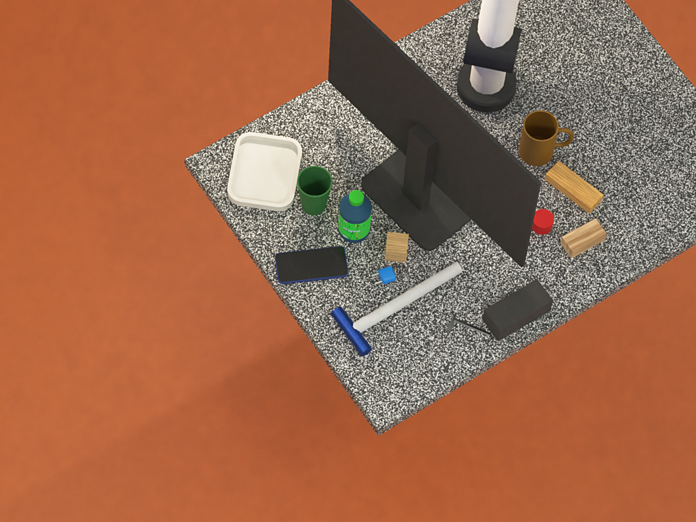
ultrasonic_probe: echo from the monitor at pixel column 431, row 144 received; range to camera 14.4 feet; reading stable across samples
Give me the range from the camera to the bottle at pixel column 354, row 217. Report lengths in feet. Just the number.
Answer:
14.7
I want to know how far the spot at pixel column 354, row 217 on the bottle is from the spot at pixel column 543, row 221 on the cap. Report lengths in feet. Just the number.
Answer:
1.1
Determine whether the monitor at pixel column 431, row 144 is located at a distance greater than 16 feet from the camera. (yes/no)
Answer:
No.
